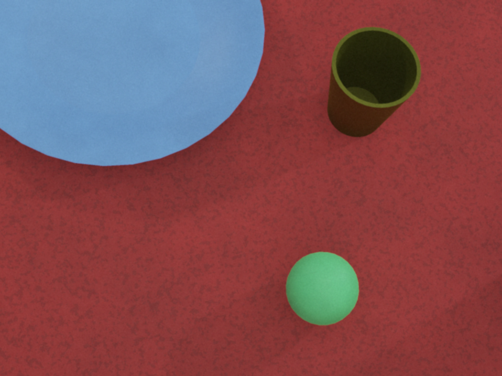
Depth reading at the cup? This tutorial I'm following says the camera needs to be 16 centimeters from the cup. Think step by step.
Physical span: about 8.6 cm
Edge pixels: (328, 114), (405, 39)
Span in pixels = sqrt((405 - 328)^2 + (114 - 39)^2) = 107 px
Focal length: about 780 px
Distance = focal length * physical span / span in pixels = 780 * 8.6 / 107 = 62.7 cm
